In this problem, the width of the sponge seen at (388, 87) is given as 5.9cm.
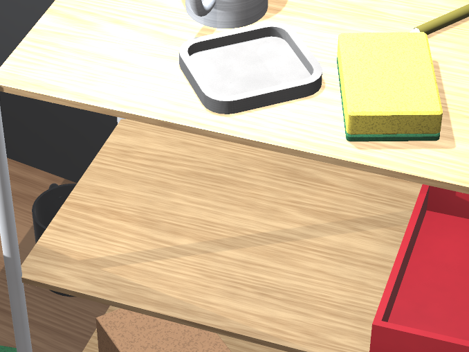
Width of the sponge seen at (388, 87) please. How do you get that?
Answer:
Actual span ≈ 5.9 cm (as stated)
Answer: 5.9 cm
